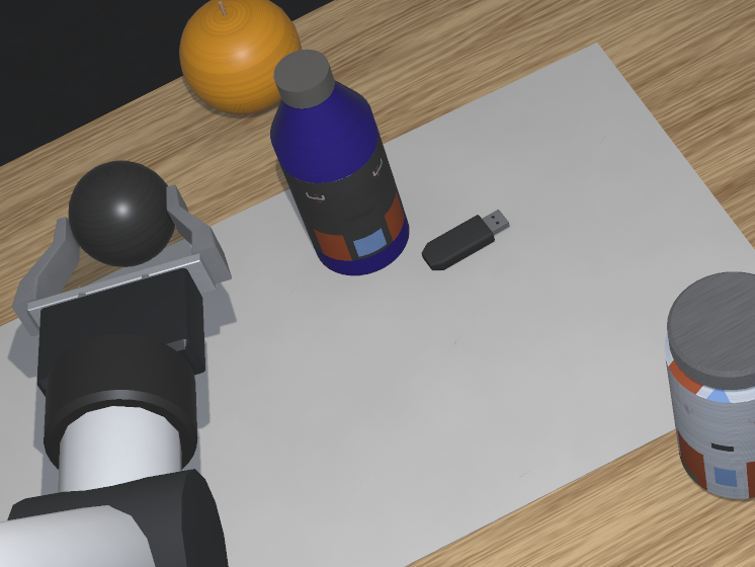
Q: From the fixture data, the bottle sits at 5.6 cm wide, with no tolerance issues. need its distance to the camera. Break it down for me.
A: True span ≈ 5.6 cm (your figure)
Edges: (286, 178), (382, 144)
Span in the image = √((382 − 286)² + (178 − 144)²) = 102 px
Focal length ≈ 1750 px
Distance = focal length × true span / span in the image = 1750 × 5.6 / 102 = 96.1 cm
